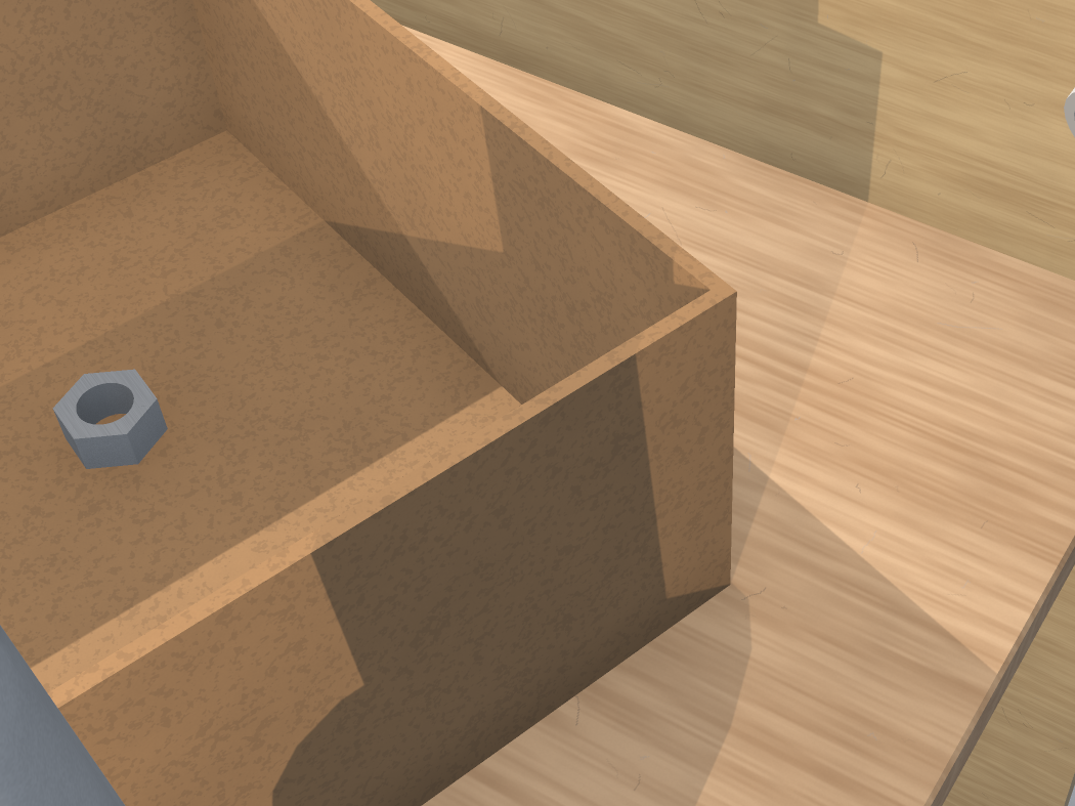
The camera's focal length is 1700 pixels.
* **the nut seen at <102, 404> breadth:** 4 cm
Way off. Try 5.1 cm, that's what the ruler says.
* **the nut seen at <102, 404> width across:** 5.1 cm
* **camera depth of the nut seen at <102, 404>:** 96.1 cm
